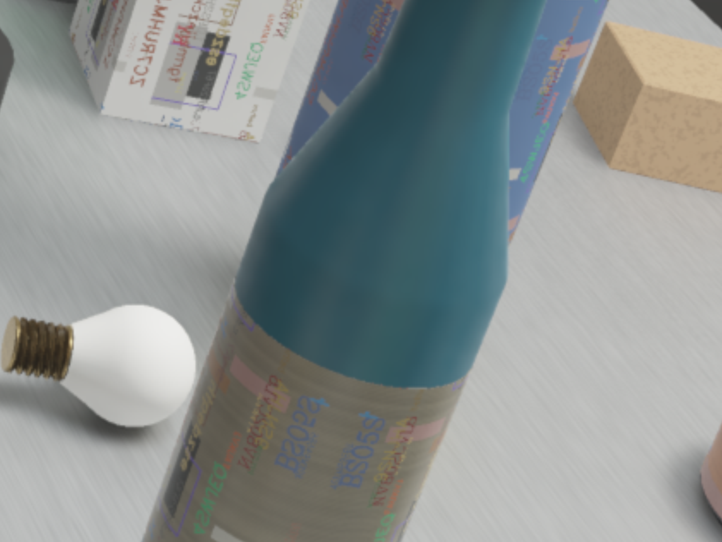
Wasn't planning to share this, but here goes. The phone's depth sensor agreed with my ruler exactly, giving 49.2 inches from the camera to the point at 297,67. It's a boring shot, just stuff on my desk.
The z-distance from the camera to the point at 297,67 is 49.2 inches.
